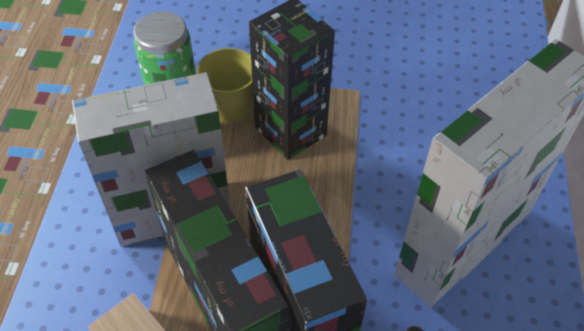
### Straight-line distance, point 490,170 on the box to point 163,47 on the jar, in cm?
Roughly 48.8 centimeters.

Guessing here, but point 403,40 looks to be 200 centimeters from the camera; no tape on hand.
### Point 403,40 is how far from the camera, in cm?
Roughly 110 centimeters.

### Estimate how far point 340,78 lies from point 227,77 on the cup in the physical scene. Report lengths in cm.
Roughly 17.6 centimeters.

